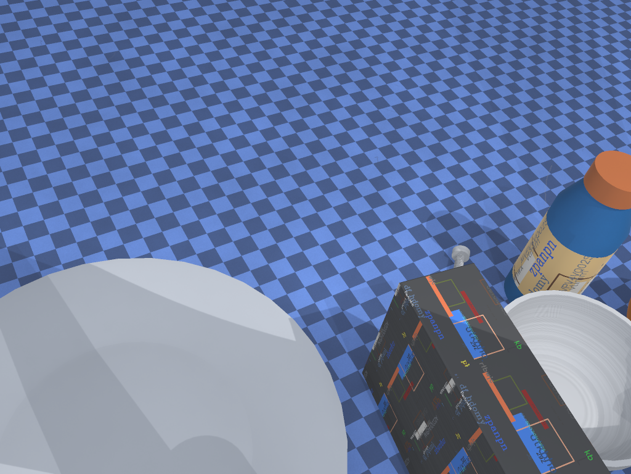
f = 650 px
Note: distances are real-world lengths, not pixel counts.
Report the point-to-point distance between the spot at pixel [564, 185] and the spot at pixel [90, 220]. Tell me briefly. Approximately 34.1 cm.
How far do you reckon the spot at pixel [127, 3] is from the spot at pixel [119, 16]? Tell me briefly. I get 2.2 cm.
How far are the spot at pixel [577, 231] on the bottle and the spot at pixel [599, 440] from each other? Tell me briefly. My estimate is 11.4 cm.
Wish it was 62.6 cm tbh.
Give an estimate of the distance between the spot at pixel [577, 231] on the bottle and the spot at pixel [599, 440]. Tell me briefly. I'd say 11.4 cm.
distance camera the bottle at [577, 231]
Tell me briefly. Its depth is about 34.6 cm.
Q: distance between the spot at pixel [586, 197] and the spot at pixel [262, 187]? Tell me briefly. Approximately 20.8 cm.
